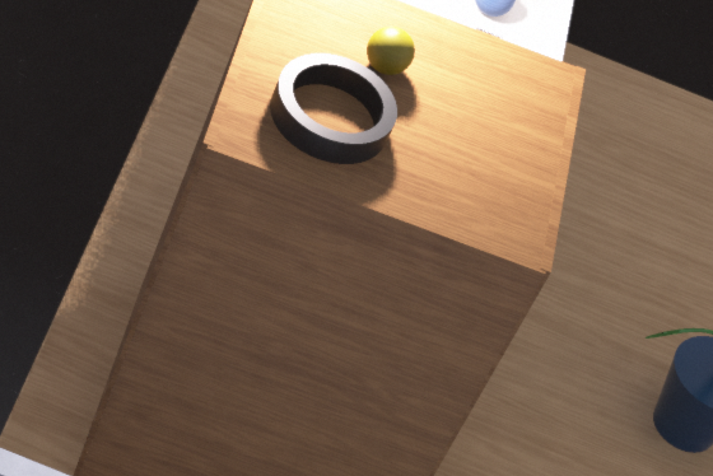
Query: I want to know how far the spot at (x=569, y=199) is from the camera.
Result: 8.3 feet
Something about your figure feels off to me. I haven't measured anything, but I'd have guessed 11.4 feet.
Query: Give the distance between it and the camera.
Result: 8.3 feet
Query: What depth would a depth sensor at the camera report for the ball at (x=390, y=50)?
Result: 6.1 feet
